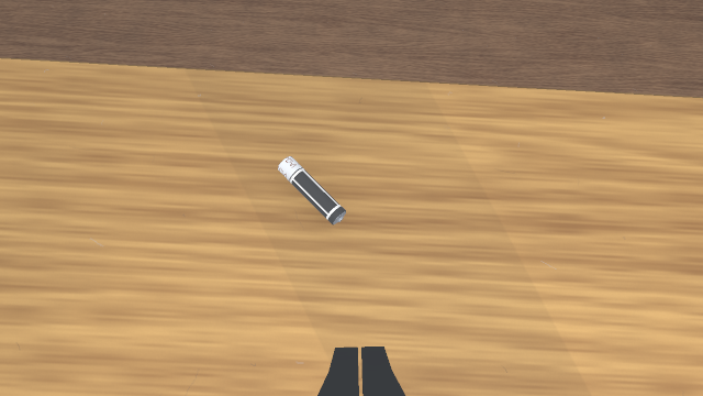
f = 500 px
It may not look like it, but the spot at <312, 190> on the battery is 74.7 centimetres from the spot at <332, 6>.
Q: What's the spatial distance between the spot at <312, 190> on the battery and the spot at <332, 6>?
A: 74.7 centimetres
